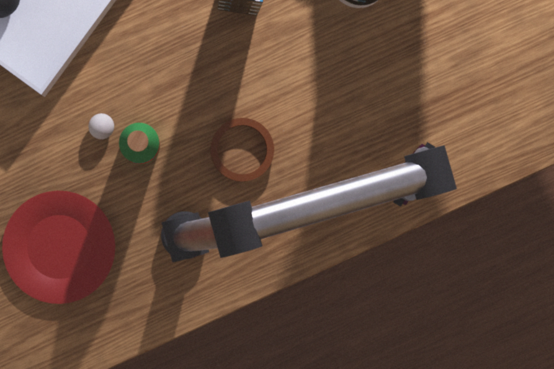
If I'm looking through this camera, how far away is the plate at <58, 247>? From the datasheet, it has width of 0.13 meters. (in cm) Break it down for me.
Real size = 13.0 cm, as given
Edge pixels: (8, 272), (108, 222)
Apparent size = sqrt((108 - 8)**2 + (272 - 222)**2) = 112 px
Focal length ~ 1880 px
Distance = focal length * real size / apparent size = 1880 * 13.0 / 112 = 218.2 cm
